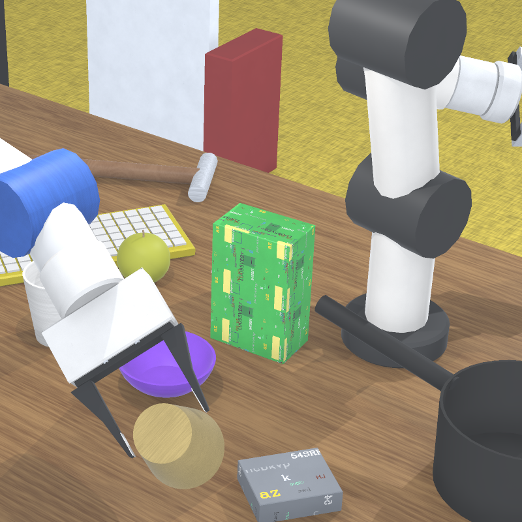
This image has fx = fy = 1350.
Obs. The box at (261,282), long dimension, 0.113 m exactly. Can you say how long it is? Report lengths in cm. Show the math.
Actual size ≈ 11.3 cm (given)
So the length is 11.3 cm.
